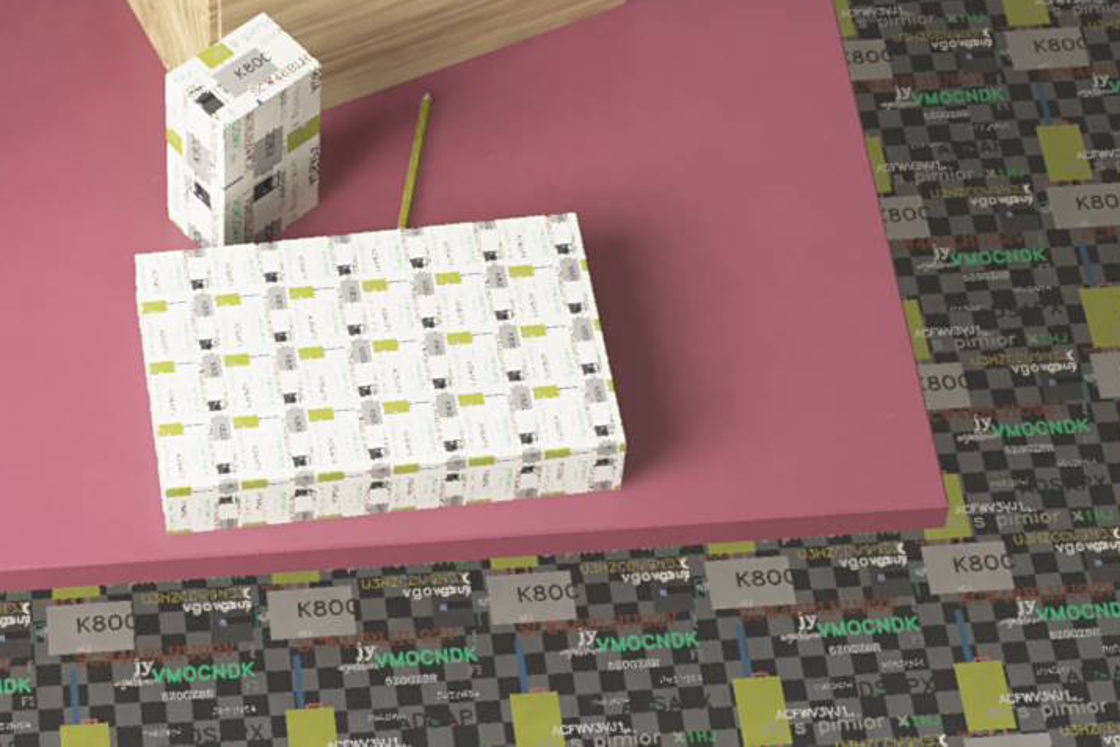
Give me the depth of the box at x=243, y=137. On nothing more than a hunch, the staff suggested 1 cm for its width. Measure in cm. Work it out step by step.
Actual size: about 10.5 cm
Endpoints: (168, 131), (319, 131)
Size in the image = 319 - 168 = 151 px
Focal length: about 3960 px
Depth = focal length * actual size / size in the image = 3960 * 10.5 / 151 = 275.4 cm
